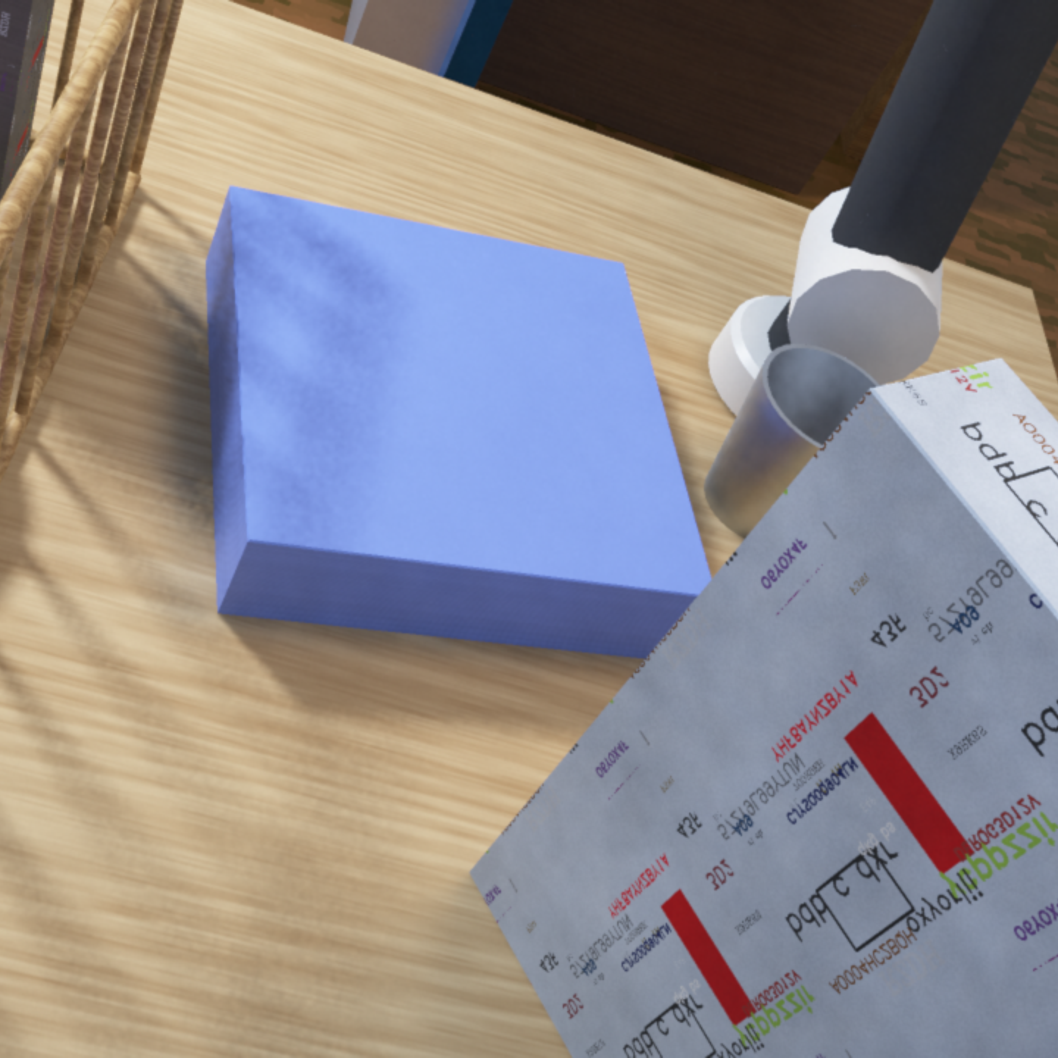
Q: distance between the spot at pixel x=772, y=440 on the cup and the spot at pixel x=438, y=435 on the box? ~17.8cm
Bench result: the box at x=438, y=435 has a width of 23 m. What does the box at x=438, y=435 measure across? I think there's been a mix-up: it looks like 23cm, not 23 m.
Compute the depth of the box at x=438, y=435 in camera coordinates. ~70cm
